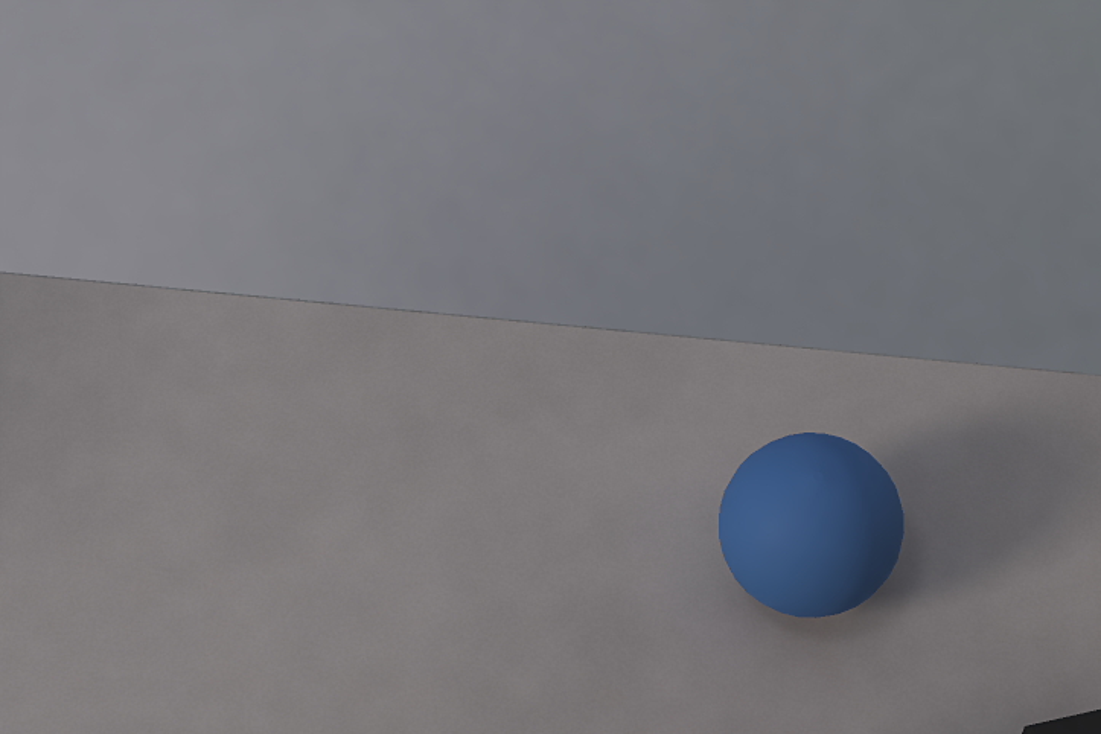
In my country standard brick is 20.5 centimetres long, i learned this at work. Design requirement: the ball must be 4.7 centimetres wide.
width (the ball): 4.2 centimetres
